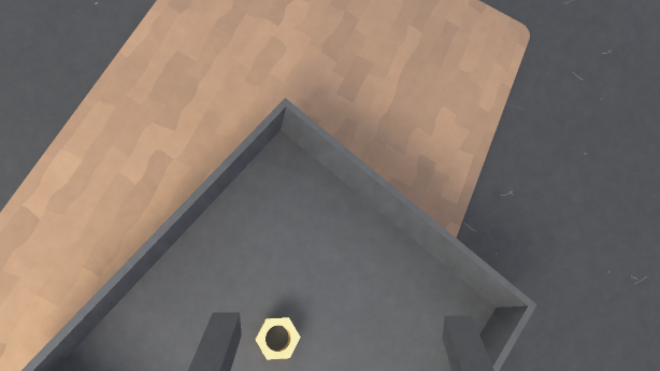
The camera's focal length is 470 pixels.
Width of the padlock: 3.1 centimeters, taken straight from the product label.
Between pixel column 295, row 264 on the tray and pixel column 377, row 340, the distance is 8 centimeters.
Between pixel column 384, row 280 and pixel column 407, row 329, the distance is 3.9 centimeters.
